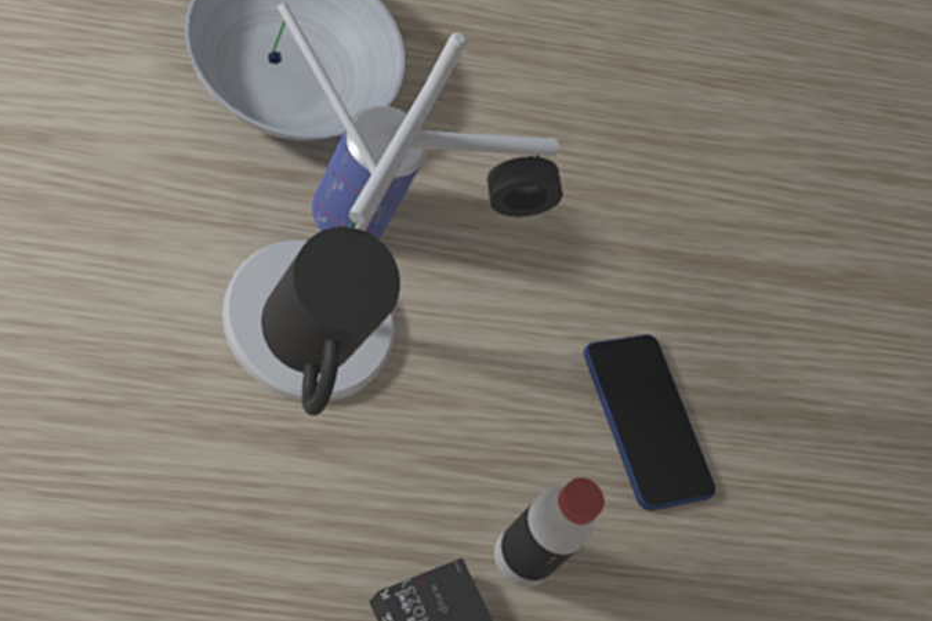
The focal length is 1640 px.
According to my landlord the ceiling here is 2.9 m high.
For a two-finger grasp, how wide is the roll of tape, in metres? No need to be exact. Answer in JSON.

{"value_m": 0.05}

